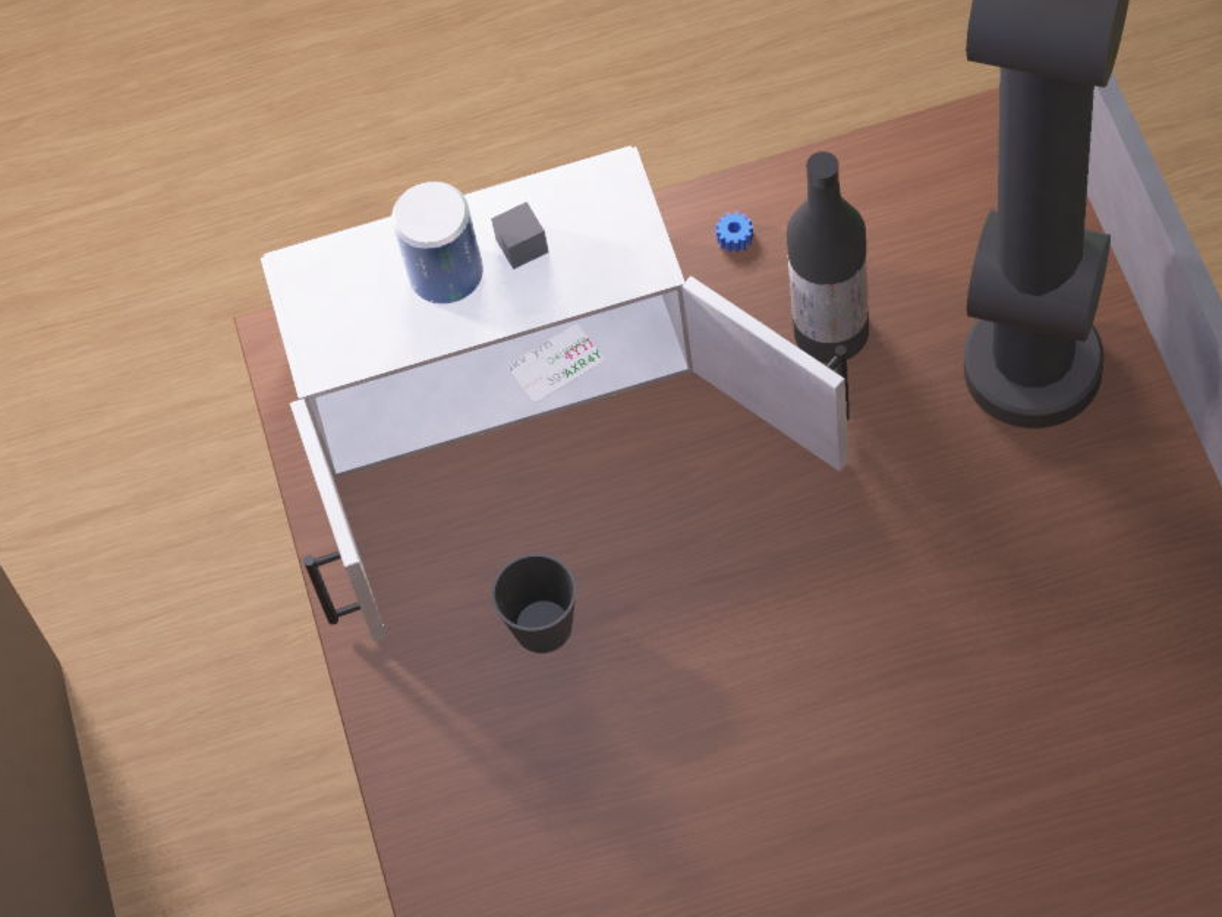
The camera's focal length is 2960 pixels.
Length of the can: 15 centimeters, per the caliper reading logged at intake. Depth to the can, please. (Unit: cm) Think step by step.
Actual span ~ 15.0 cm (from the question)
Edges: (422, 185), (455, 301)
Span in pixels = sqrt((455 - 422)**2 + (301 - 185)**2) = 121 px
Distance from the camera = focal length * actual span / span in pixels = 2960 * 15.0 / 121 = 366.9 cm
